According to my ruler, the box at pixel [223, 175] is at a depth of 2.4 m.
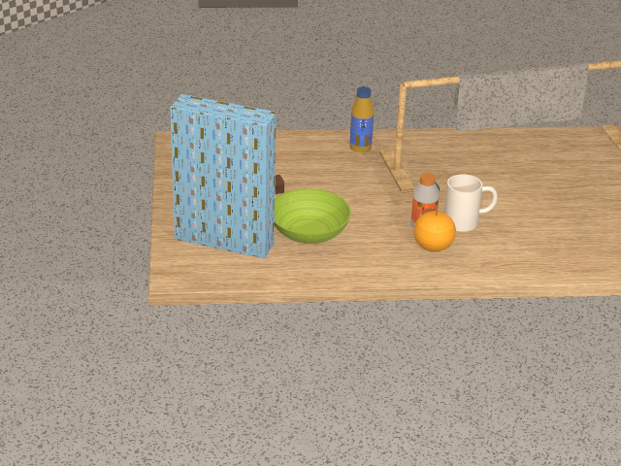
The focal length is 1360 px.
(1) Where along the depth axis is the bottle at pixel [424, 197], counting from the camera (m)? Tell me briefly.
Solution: The z-distance from the camera to the bottle at pixel [424, 197] is 2.52 m.
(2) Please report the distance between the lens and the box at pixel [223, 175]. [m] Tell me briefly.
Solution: The distance from the camera to the box at pixel [223, 175] is 2.4 m.
